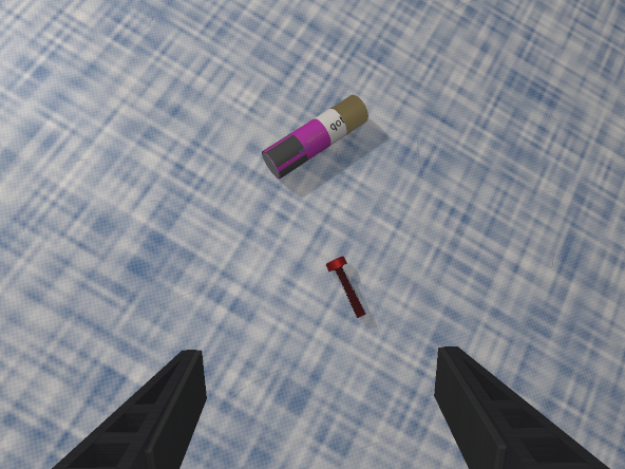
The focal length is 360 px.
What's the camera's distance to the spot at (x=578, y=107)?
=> 25.2 cm.
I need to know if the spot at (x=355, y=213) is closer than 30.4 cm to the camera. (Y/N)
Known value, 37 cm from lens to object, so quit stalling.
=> N.
